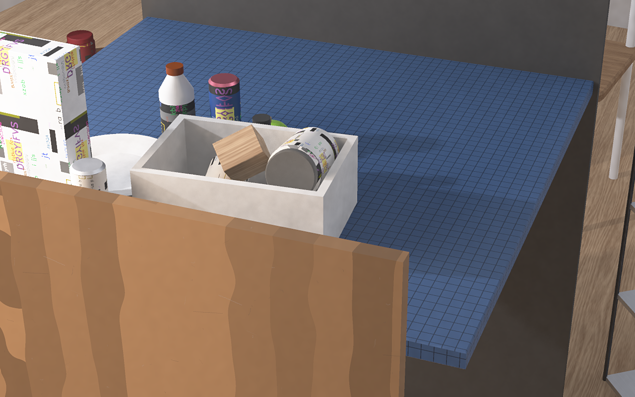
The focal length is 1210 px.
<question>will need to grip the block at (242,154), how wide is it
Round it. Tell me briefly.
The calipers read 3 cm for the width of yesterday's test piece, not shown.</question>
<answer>It measures about 7 cm.</answer>
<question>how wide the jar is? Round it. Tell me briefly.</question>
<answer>I'd put it at 8 cm.</answer>
